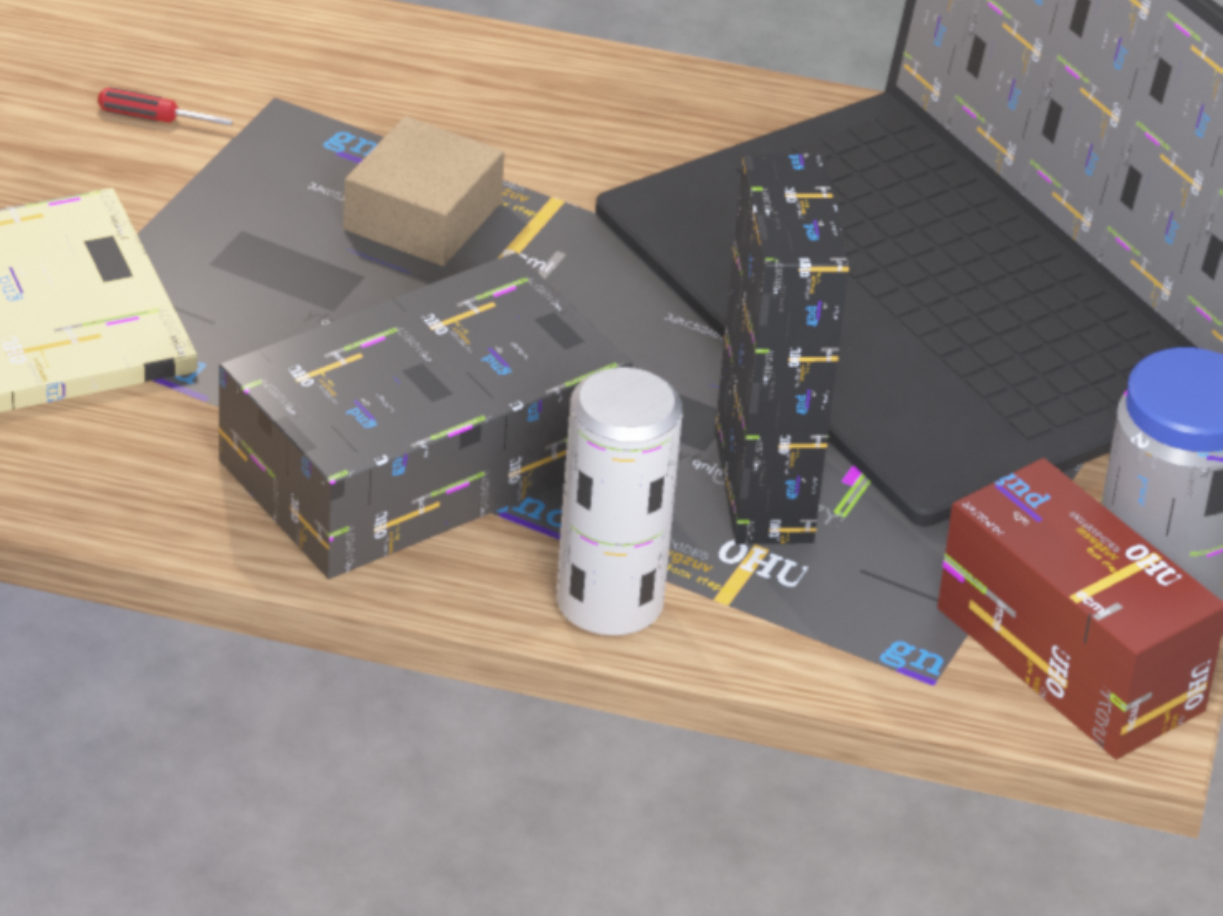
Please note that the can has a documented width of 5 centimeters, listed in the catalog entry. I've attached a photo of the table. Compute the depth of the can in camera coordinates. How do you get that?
Real size ≈ 5.0 cm (as stated)
Edge pixels: (563, 497), (672, 506)
Apparent size = √((672 − 563)² + (506 − 497)²) = 109 px
Focal length ≈ 4360 px
Depth = focal length × real size / apparent size = 4360 × 5.0 / 109 = 200.0 cm
